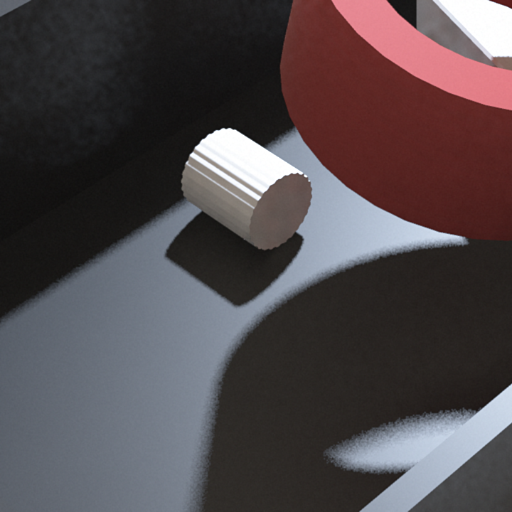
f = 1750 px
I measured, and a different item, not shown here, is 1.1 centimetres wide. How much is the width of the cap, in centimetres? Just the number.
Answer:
2.5
